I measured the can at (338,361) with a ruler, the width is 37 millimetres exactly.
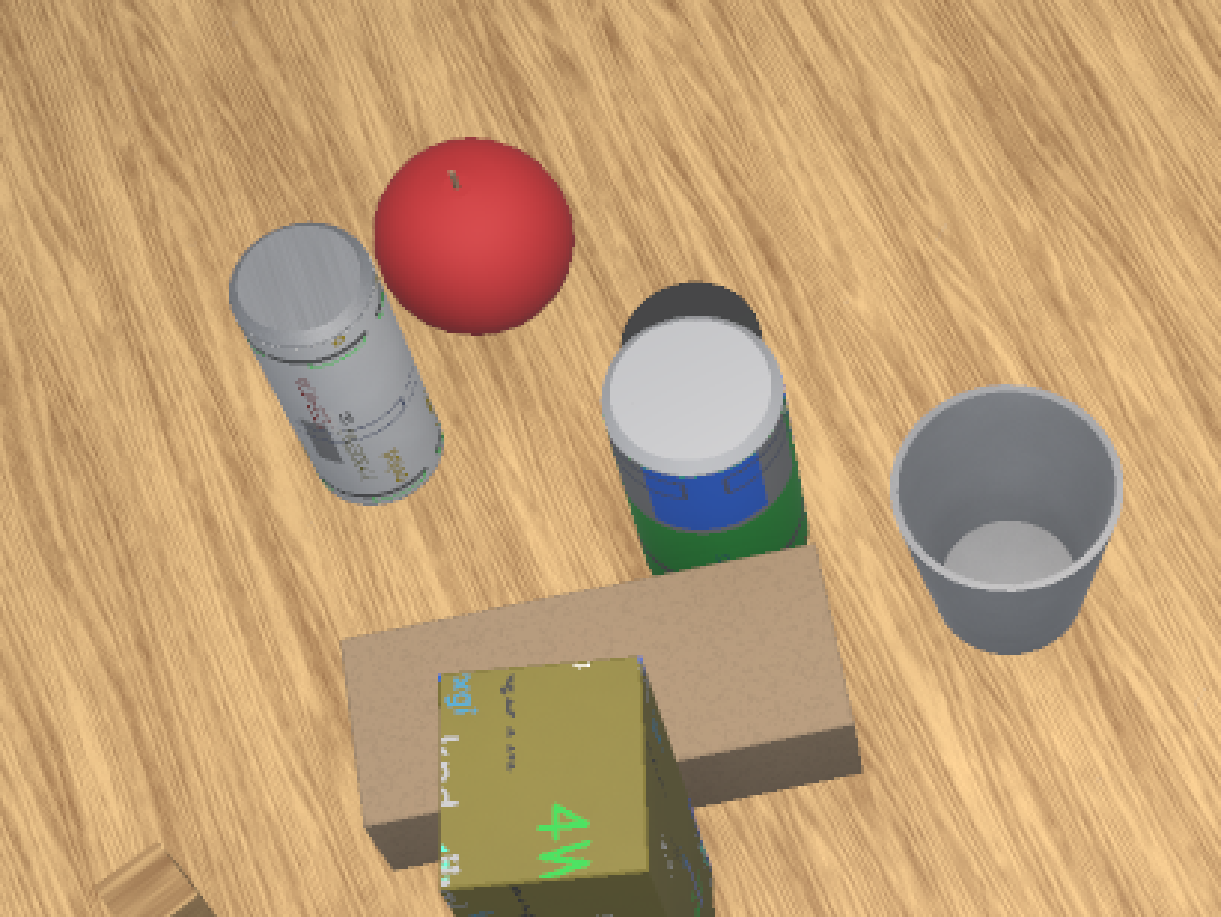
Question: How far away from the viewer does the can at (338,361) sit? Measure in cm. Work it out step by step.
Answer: Actual span ≈ 3.7 cm, as given
Opposite edges: (277, 394), (400, 333)
Span in the image = sqrt((400 - 277)^2 + (394 - 333)^2) = 137 px
Focal length ≈ 2700 px
Distance from the camera = focal length * actual span / span in the image = 2700 * 3.7 / 137 = 72.9 cm
